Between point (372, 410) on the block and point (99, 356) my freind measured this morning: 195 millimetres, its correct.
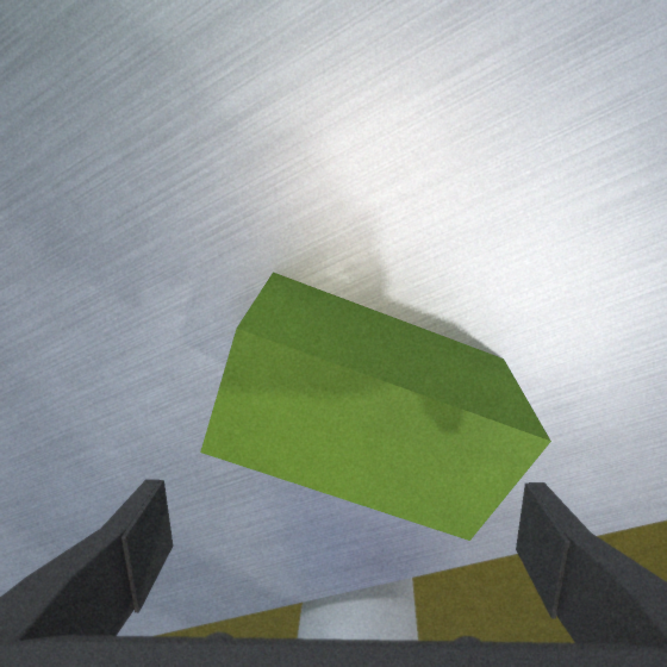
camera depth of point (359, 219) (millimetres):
222
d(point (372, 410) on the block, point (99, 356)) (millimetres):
195
